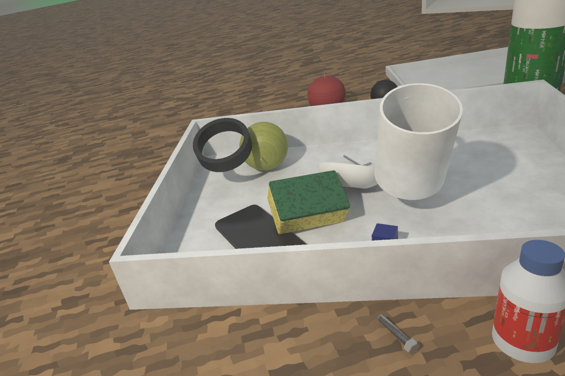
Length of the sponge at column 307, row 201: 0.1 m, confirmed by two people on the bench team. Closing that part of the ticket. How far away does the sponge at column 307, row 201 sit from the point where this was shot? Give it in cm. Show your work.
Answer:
Real size ~ 10.0 cm, as given
Endpoints: (270, 208), (345, 194)
Size in the image = sqrt((345 - 270)**2 + (208 - 194)**2) = 76 px
Focal length ~ 440 px
Distance = focal length * real size / size in the image = 440 * 10.0 / 76 = 57.9 cm
